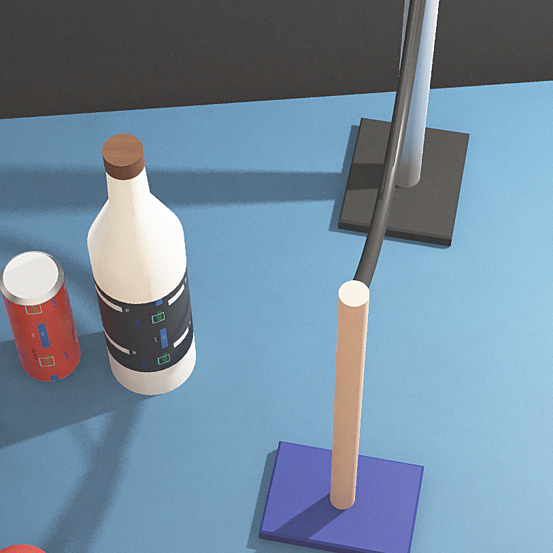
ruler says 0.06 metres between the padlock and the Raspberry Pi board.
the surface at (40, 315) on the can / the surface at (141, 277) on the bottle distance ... 0.12 metres
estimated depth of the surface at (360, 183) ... 1.51 metres
